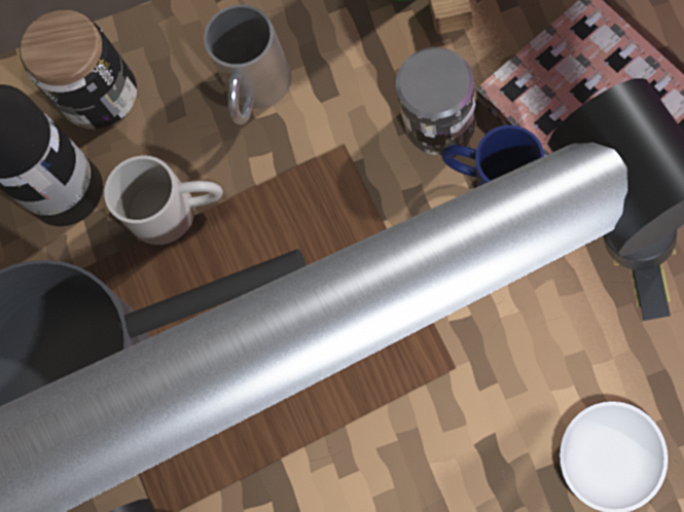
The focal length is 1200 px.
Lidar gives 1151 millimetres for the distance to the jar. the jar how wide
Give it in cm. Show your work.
Distance from the camera = 115.1 cm (given)
Edge pixels: (48, 97), (109, 40)
Size in pixels = √((109 − 48)² + (97 − 40)²) = 83 px
Physical size = distance from the camera × size in pixels ÷ focal length = 115.1 × 83 ÷ 1200 = 8.0 cm
